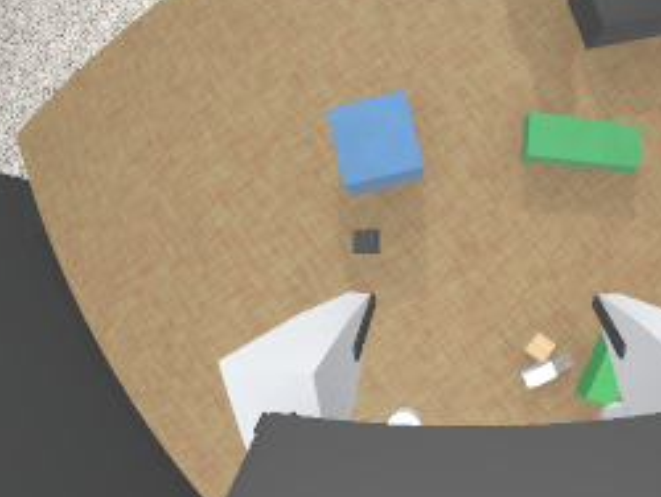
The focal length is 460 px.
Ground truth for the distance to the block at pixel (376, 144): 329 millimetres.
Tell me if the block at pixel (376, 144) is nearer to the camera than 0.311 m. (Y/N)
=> N
